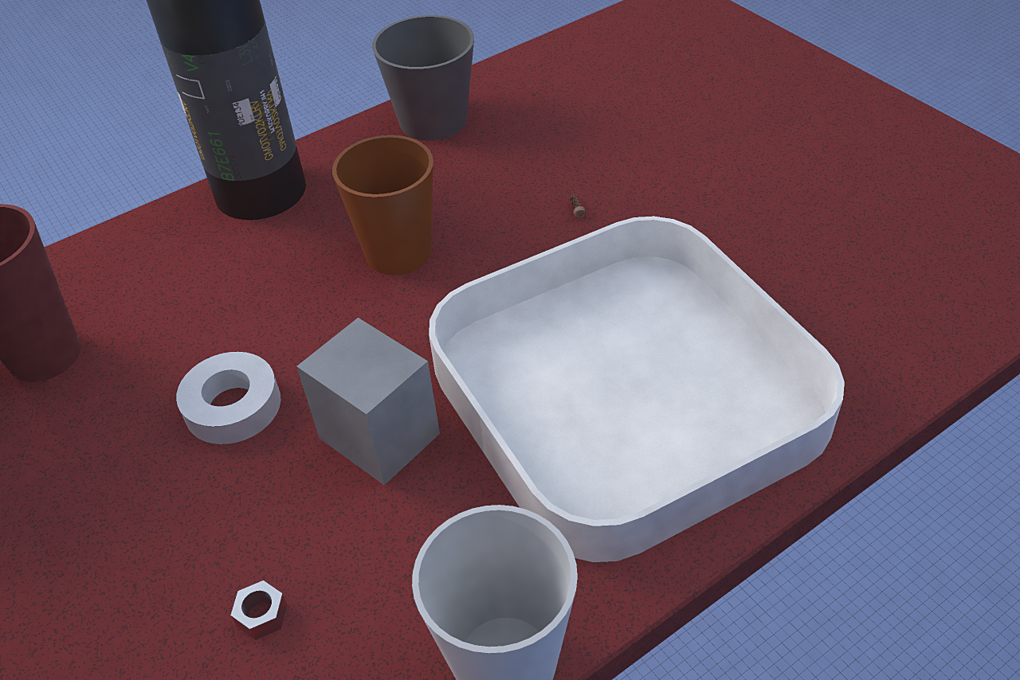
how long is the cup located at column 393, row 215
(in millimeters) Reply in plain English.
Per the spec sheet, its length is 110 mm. The answer is 110 mm.
